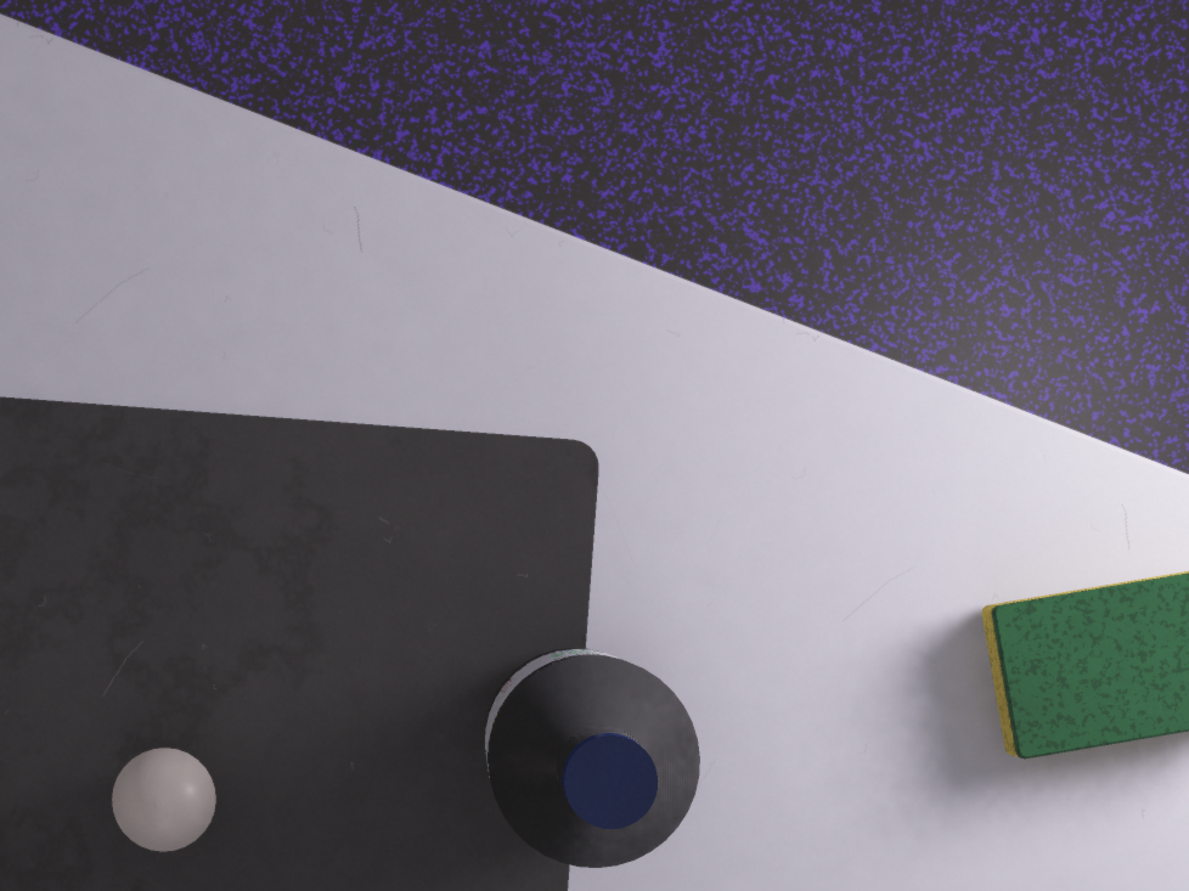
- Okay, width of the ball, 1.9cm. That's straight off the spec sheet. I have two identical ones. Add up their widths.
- 3.8cm
